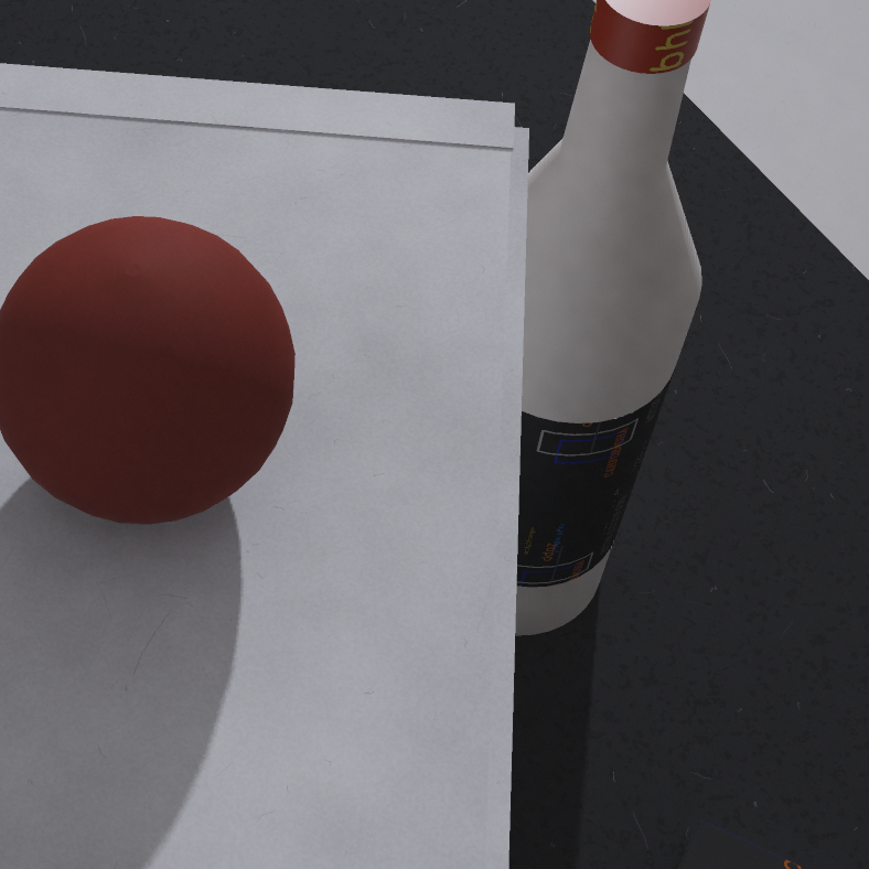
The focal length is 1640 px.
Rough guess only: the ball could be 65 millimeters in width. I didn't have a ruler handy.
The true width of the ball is 54 millimeters.
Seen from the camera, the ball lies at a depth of 276 millimeters.
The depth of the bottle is 509 millimeters.
